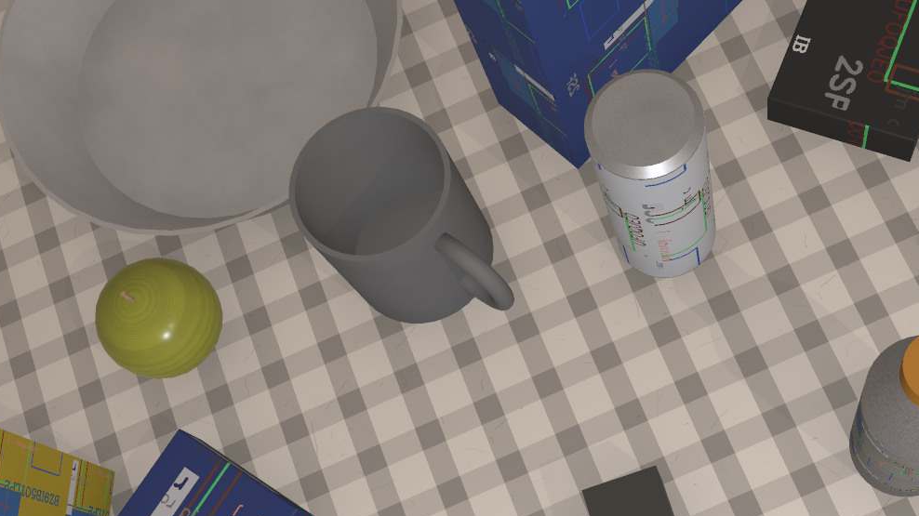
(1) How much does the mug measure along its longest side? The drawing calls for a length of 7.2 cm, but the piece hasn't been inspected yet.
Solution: My estimate is 11.9 cm.
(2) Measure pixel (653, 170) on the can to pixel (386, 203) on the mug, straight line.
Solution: Around 21.1 cm, point to point.
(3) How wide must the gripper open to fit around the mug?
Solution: It's about 7.5 cm across.
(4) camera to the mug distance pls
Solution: About 68.8 cm.
